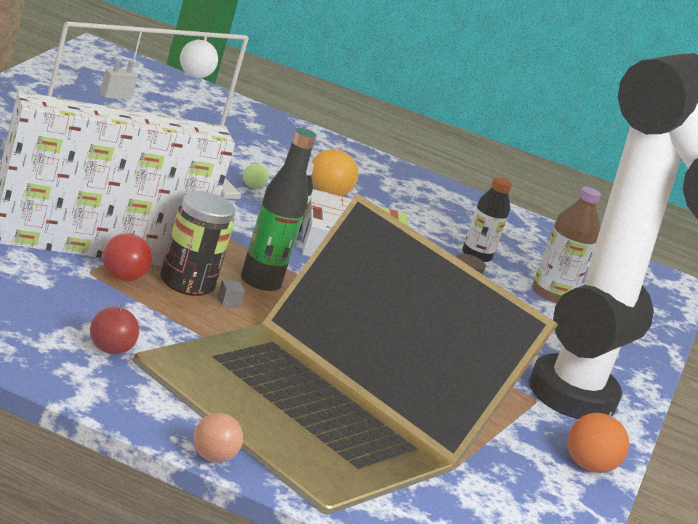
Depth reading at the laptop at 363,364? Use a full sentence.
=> The distance between the lens and the laptop at 363,364 is 230 cm.
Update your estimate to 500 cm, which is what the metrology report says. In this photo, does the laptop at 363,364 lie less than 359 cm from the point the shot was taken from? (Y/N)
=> N
